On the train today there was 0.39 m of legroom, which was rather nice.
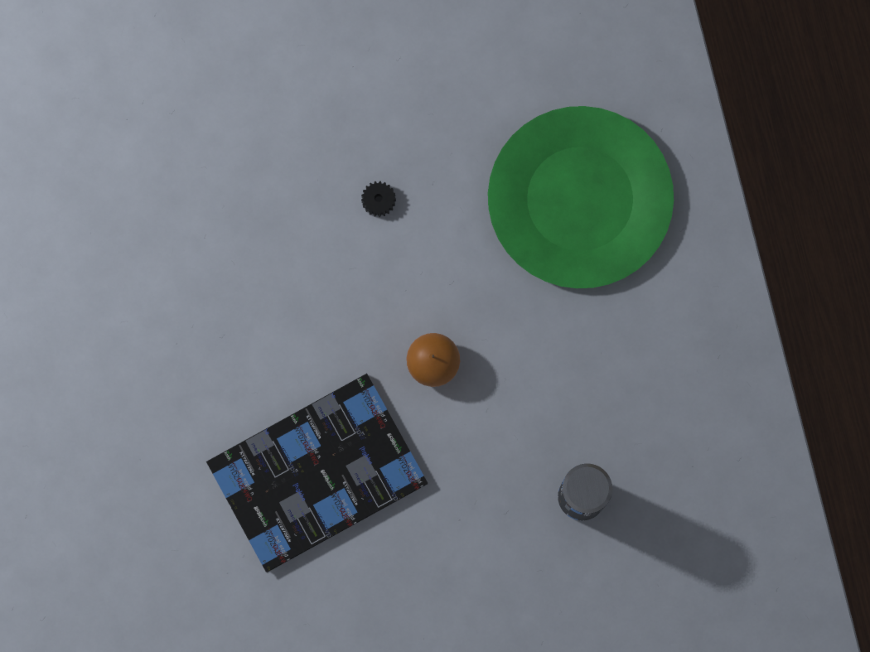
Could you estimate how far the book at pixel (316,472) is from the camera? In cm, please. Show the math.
Actual size ~ 20.4 cm
Edges: (236, 517), (397, 428)
Apparent size = sqrt((397 - 236)**2 + (517 - 428)**2) = 184 px
Focal length ~ 2730 px
Distance from the camera = focal length * actual size / apparent size = 2730 * 20.4 / 184 = 302.7 cm
